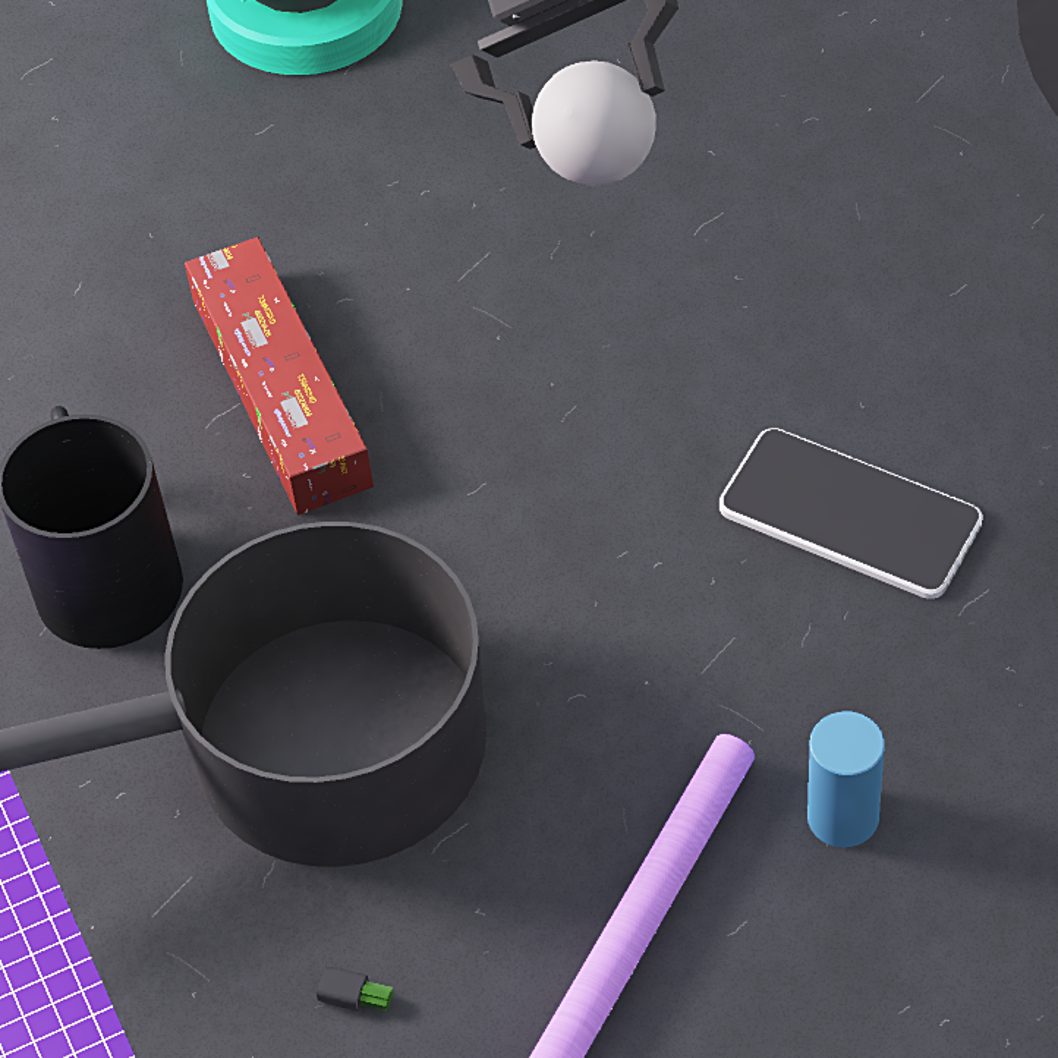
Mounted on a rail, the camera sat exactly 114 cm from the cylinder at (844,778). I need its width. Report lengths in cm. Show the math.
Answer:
Depth = 114.0 cm (from the question)
Edge pixels: (809, 777), (880, 781)
Apparent span = √((880 - 809)² + (781 - 777)²) = 71 px
Focal length ≈ 2920 px
Real span = depth · apparent span / focal length = 114.0 · 71 / 2920 = 2.8 cm
